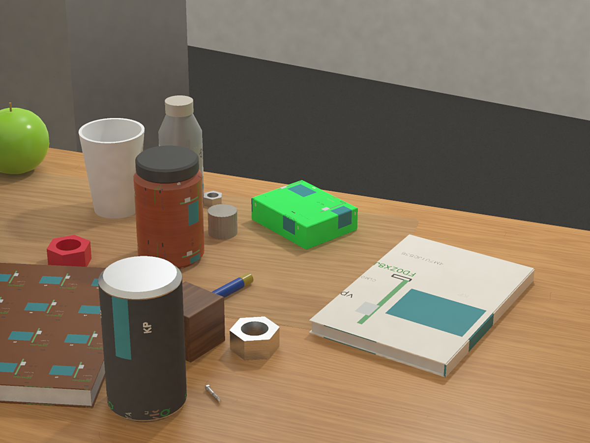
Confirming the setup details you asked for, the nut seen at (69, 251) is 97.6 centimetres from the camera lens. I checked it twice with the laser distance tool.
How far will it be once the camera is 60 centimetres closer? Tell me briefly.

Going by the figure you gave, it's 37.6 centimetres.

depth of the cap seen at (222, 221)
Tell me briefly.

102.3 centimetres.

